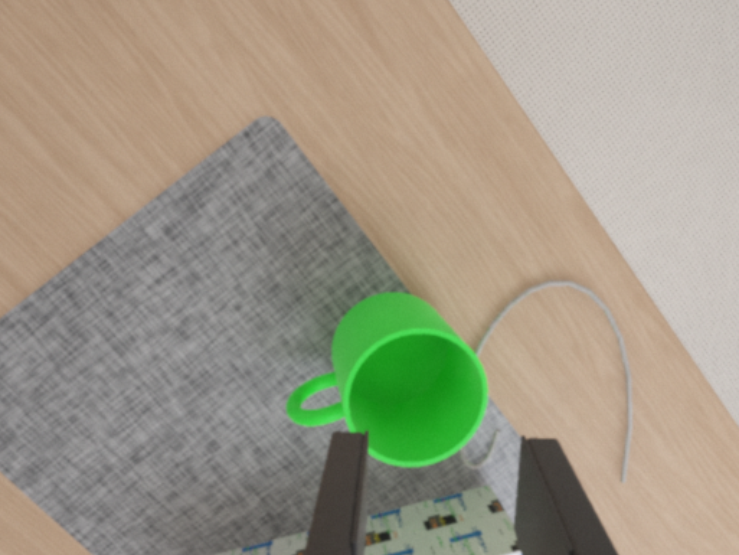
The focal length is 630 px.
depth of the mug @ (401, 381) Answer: 47.2 cm
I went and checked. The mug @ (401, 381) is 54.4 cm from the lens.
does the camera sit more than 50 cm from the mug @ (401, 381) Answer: yes
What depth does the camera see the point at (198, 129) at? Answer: 48.6 cm
